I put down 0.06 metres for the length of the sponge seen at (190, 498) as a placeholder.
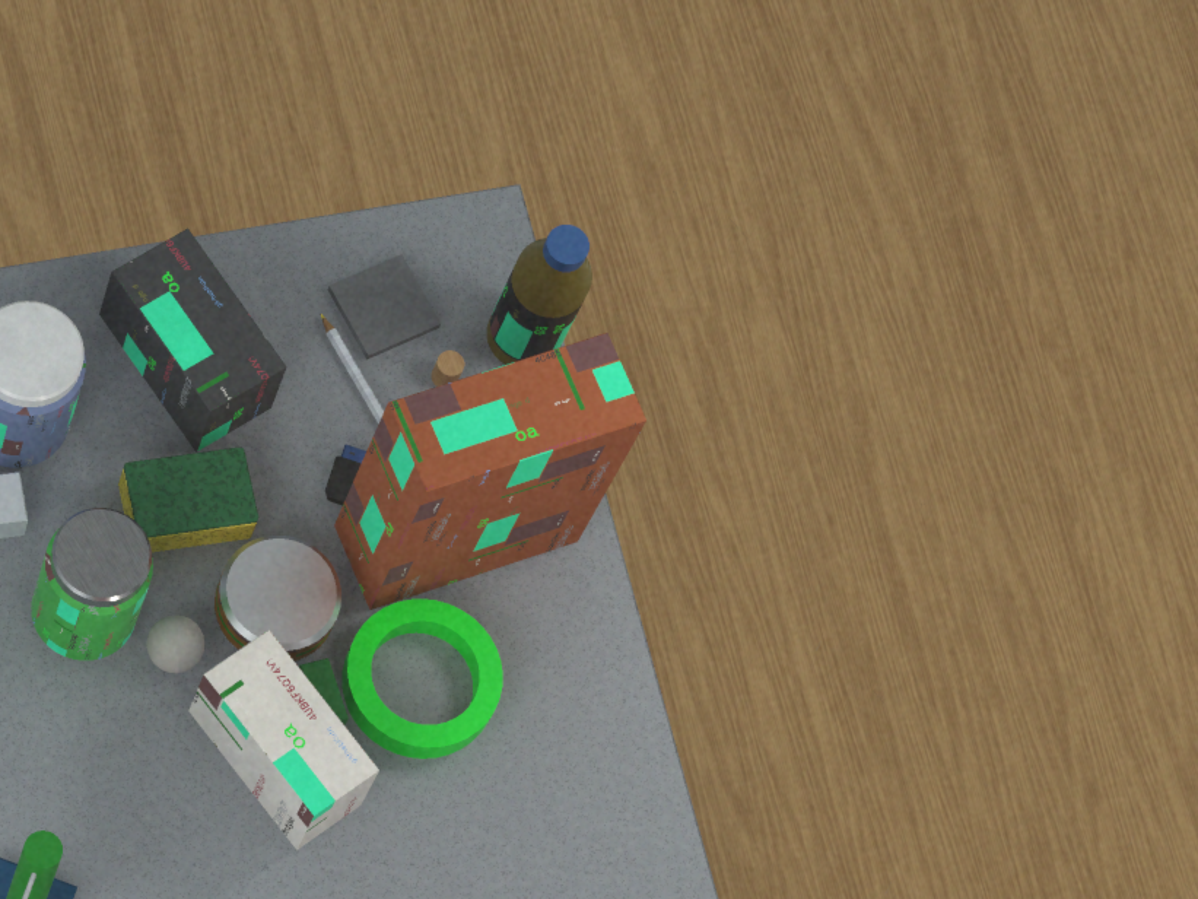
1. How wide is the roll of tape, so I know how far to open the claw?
around 0.11 metres
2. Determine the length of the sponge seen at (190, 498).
around 0.09 metres
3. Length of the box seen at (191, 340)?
around 0.14 metres
